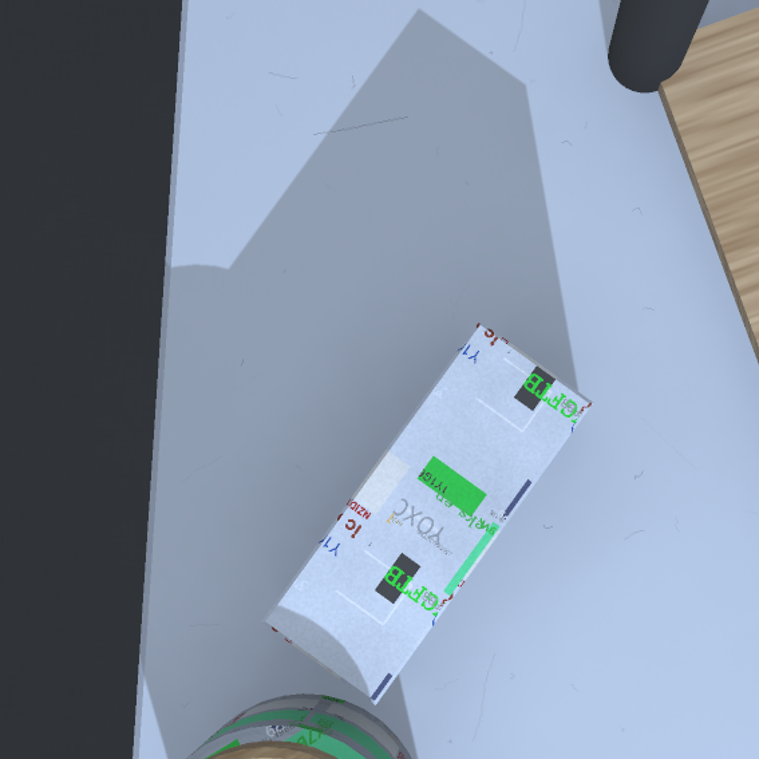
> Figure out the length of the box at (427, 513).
About 0.087 m.
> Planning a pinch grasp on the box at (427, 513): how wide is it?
About 0.033 m.
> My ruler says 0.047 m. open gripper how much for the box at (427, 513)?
0.047 m.
